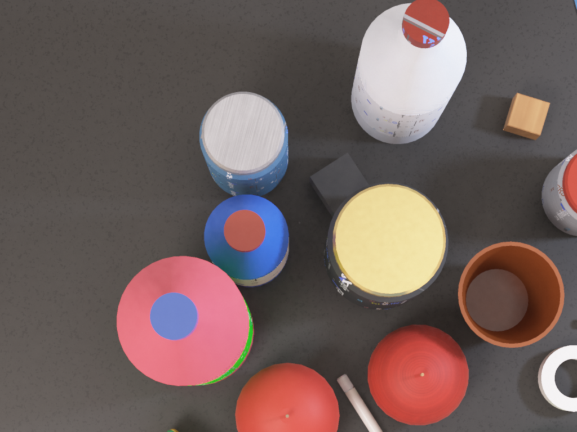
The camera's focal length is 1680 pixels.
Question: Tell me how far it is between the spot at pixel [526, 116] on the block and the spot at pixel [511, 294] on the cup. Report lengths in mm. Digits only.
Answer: 145

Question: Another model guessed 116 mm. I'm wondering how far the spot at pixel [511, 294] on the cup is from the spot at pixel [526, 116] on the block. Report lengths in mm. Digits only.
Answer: 145

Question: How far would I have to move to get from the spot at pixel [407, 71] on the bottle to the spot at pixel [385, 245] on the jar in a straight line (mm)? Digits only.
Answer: 138

